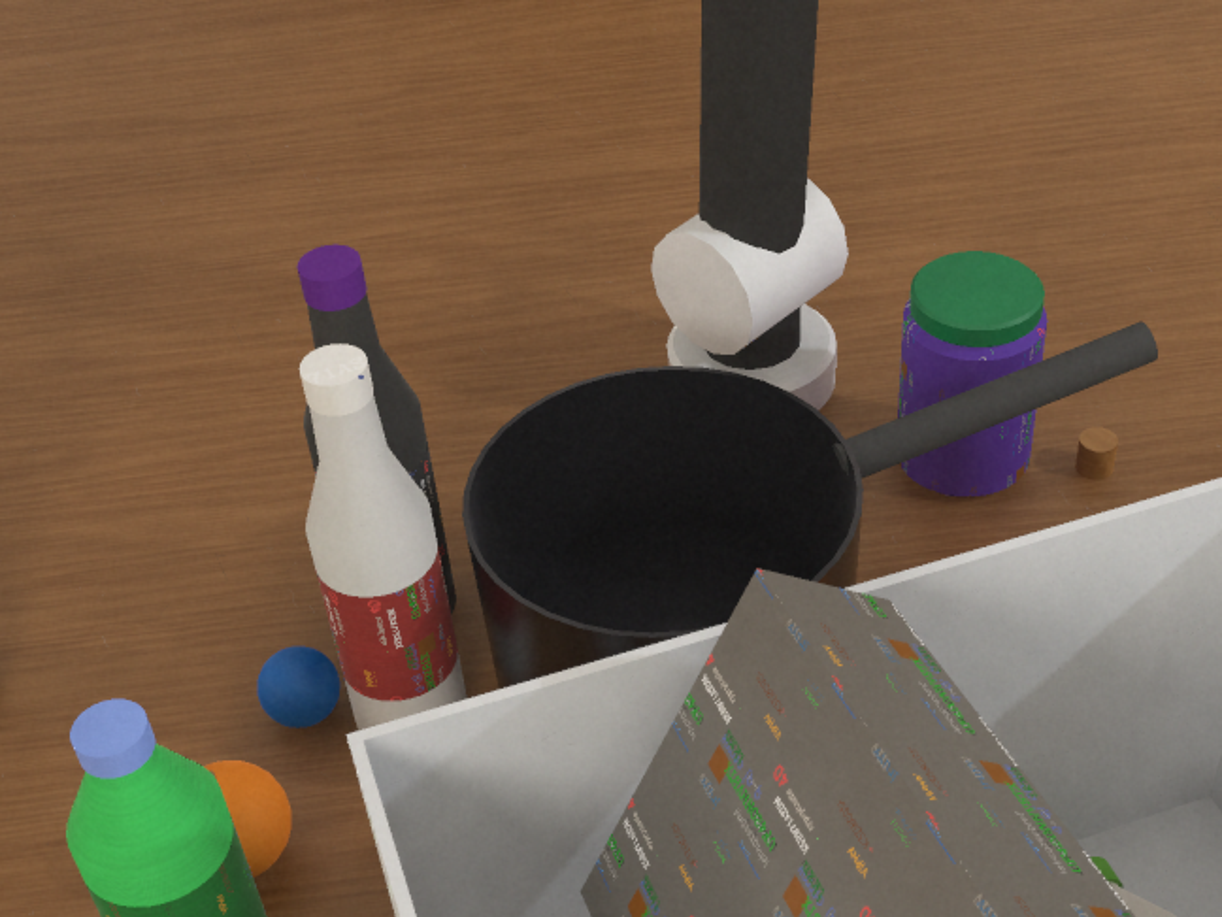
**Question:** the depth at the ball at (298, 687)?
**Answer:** The range from the camera to the ball at (298, 687) is 36 in.

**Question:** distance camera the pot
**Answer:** The range from the camera to the pot is 40.2 in.

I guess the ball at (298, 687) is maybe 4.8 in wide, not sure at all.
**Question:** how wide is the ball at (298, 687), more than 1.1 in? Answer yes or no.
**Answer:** Yes

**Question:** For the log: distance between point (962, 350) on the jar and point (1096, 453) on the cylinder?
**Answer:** The vector from point (962, 350) on the jar to point (1096, 453) on the cylinder has a length of 4.9 in.

